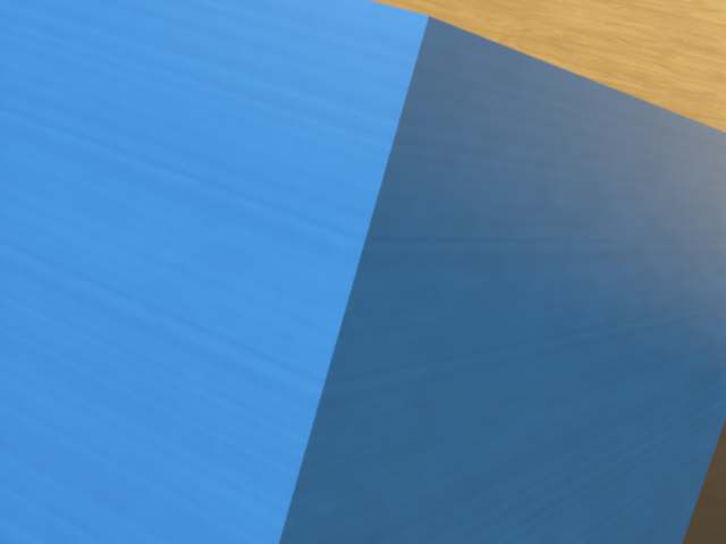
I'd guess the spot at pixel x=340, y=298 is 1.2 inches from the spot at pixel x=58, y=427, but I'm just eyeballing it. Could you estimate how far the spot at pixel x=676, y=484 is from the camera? 14.7 inches
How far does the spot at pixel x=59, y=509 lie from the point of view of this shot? 6.4 inches
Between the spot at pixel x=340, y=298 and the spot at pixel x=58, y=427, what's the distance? 1.9 inches
